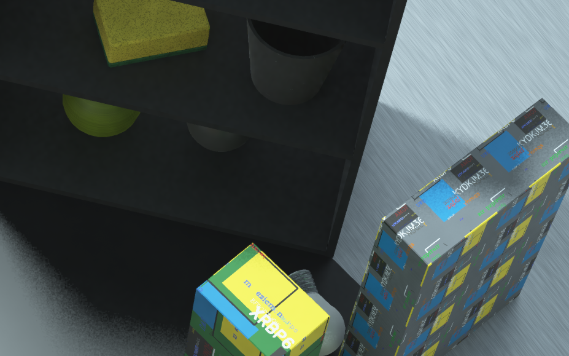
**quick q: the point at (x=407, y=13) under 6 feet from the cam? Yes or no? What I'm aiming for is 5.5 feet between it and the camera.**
no

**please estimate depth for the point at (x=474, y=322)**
6.7 feet

